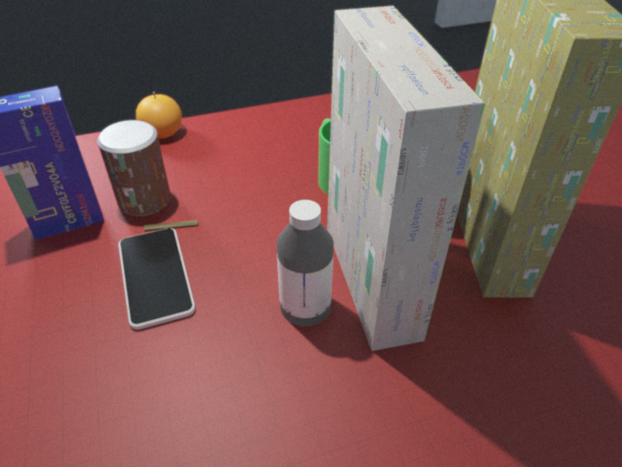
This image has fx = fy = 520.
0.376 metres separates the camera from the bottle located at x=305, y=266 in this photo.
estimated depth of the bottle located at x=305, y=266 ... 0.376 metres
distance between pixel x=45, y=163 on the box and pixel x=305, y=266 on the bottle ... 0.256 metres
